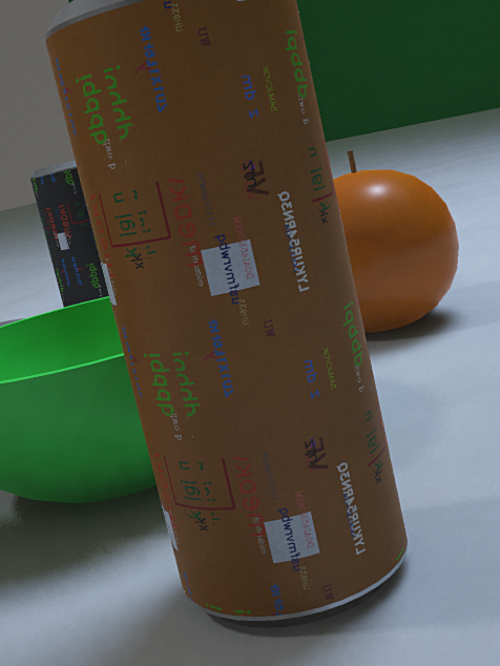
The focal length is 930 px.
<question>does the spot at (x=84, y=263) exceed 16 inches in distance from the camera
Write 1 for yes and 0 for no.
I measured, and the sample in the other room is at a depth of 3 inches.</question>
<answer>1</answer>
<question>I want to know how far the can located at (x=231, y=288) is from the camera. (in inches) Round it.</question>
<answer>7 inches</answer>
